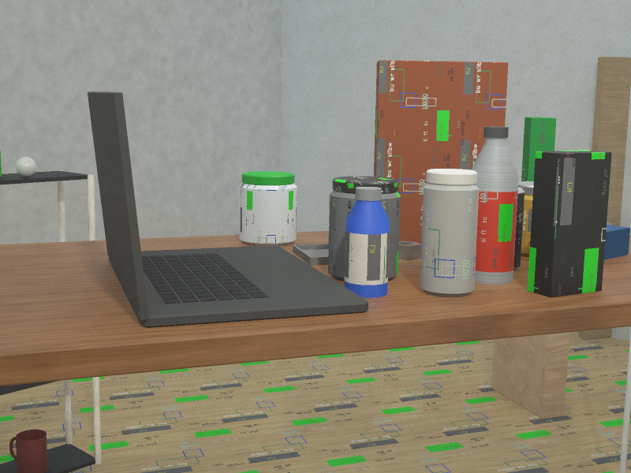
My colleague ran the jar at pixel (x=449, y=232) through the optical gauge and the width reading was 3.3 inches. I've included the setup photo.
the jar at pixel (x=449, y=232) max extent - 7.8 inches
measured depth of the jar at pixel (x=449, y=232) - 51.5 inches
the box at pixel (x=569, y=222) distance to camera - 52.6 inches
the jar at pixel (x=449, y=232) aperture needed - 3.3 inches
